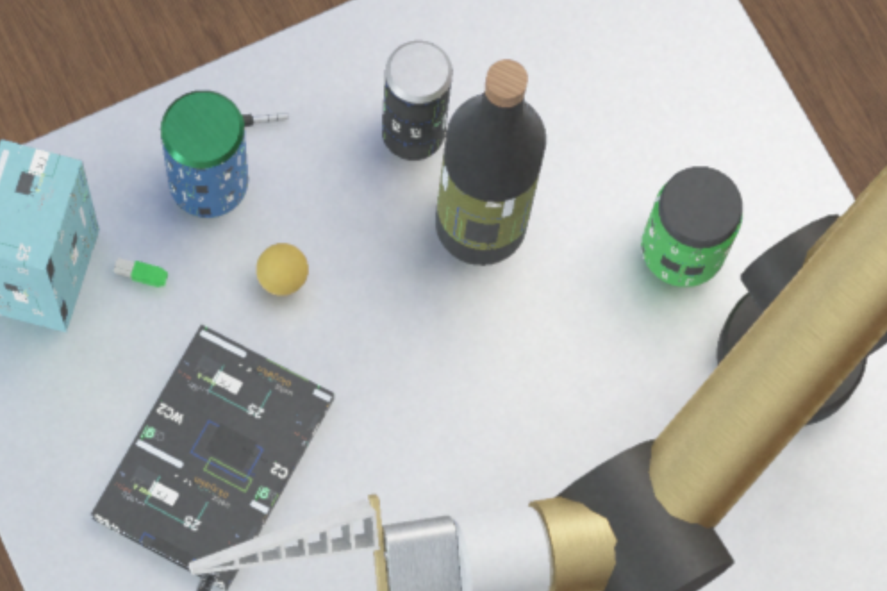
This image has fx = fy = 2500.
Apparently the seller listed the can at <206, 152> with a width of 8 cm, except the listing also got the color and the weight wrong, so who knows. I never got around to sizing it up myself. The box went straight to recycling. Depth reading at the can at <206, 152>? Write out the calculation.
Real size ≈ 6.2 cm
Endpoints: (165, 158), (245, 149)
Size in the image = √((245 − 165)² + (158 − 149)²) = 81 px
Depth = focal length × real size / size in the image = 2500 × 6.2 / 81 = 191.4 cm
